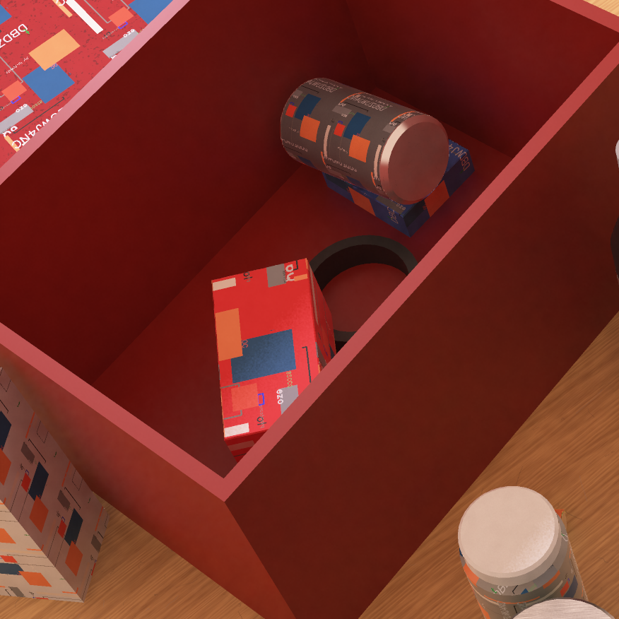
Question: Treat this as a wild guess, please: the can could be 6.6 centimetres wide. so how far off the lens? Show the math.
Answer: Actual size ≈ 6.5 cm
Edge pixels: (348, 182), (379, 97)
Size in pixels = √((379 − 348)² + (182 − 97)²) = 90 px
Focal length ≈ 1920 px
Distance from the camera = focal length × actual size ÷ size in pixels = 1920 × 6.5 ÷ 90 = 138.7 cm
